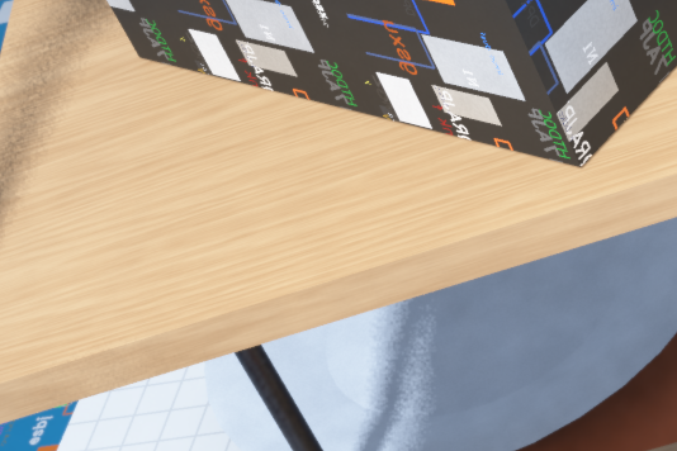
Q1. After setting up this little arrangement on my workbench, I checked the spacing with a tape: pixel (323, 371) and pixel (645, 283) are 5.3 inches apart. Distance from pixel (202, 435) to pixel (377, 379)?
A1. 3 inches

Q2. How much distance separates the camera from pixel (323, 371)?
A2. 38.2 inches

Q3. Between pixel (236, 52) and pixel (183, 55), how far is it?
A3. 1 inch

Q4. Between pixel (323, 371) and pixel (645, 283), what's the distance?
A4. 5.3 inches

